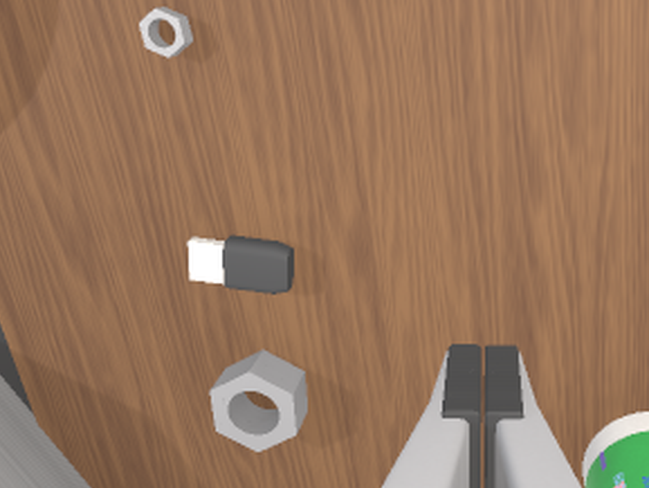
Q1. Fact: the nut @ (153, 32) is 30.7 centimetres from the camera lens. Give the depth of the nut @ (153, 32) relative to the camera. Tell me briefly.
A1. It's 30.7 centimetres away.

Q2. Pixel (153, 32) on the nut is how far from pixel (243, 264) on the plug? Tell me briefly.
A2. It comes to 9.9 centimetres.

